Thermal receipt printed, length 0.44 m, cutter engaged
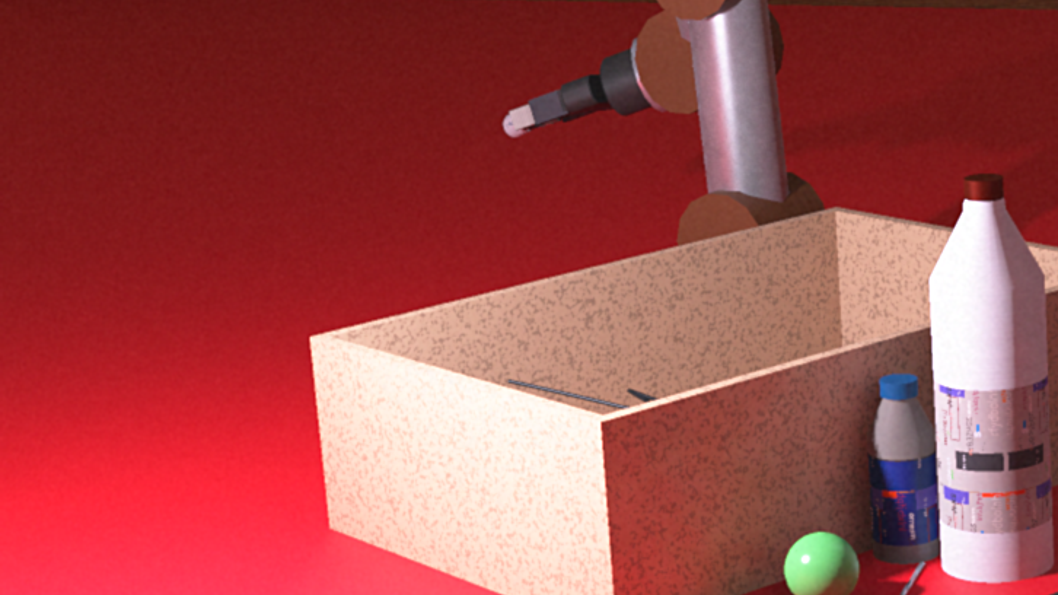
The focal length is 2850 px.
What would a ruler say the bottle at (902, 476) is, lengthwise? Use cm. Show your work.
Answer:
Distance ≈ 225.2 cm
Edges: (898, 373), (907, 563)
Span in pixels = √((907 - 898)² + (563 - 373)²) = 190 px
Real span = distance × span in pixels / focal length = 225.2 × 190 / 2850 = 15.0 cm
